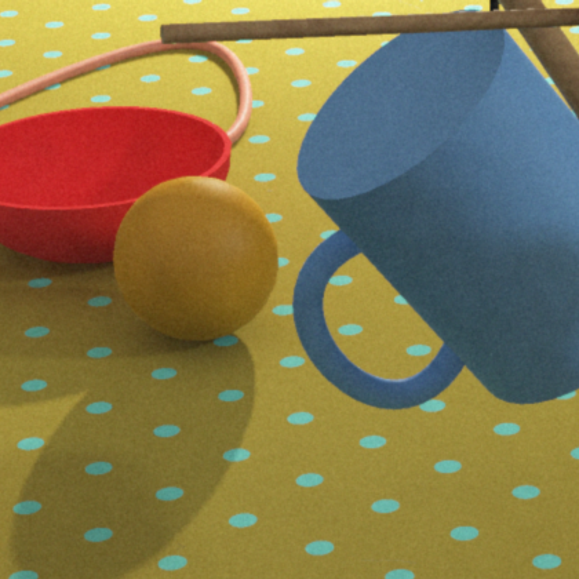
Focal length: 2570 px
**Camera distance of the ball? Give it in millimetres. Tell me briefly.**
The ball sits 1013 millimeters from the camera.

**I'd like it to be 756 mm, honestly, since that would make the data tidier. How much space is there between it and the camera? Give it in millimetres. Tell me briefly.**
The ball sits 1013 millimeters from the camera.

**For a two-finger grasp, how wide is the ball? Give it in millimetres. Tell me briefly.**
Width-wise, the ball comes in at 65 millimeters.

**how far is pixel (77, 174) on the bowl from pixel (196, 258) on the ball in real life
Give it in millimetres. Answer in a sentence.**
The straight-line distance between pixel (196, 258) on the ball and pixel (77, 174) on the bowl is 198 millimeters.

